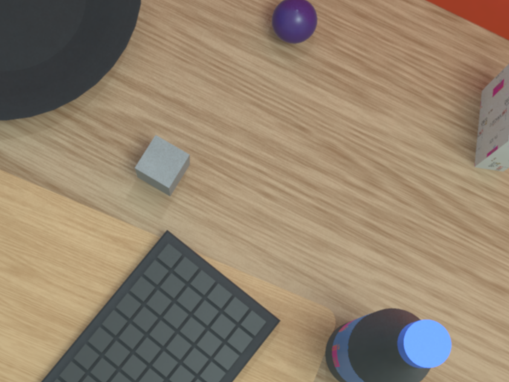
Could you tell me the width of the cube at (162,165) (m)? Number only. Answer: 0.04
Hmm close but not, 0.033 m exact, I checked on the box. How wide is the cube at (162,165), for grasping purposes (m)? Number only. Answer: 0.033
